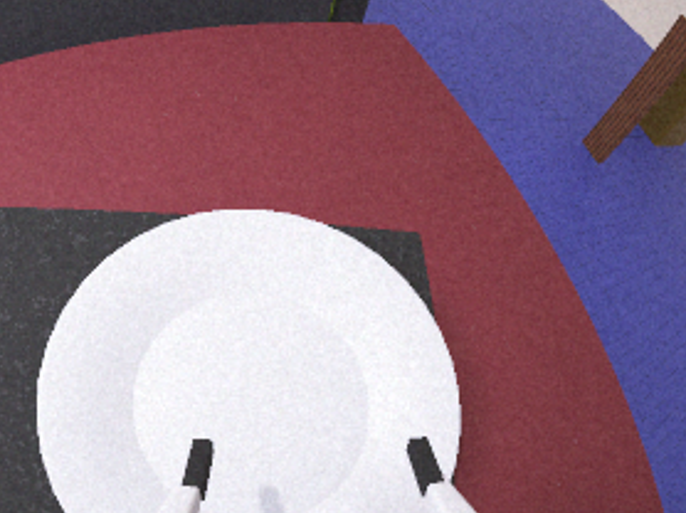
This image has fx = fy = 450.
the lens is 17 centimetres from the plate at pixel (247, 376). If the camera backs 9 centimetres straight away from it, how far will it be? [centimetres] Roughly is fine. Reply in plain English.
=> Going by the figure you gave, it's 26 centimetres.
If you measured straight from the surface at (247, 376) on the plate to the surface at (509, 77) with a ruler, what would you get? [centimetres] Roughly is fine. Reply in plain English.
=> Straight line: 161 centimetres.
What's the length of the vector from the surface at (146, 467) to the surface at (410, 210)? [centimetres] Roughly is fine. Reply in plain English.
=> I get 18 centimetres.
